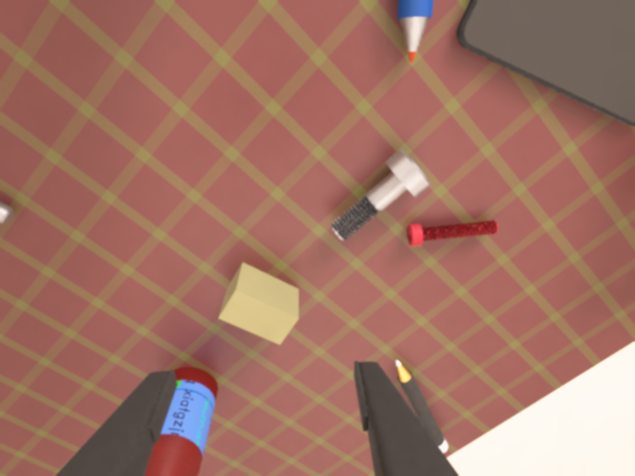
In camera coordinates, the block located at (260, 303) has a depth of 0.26 metres.
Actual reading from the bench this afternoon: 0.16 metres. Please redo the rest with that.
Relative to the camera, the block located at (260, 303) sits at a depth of 0.16 metres.
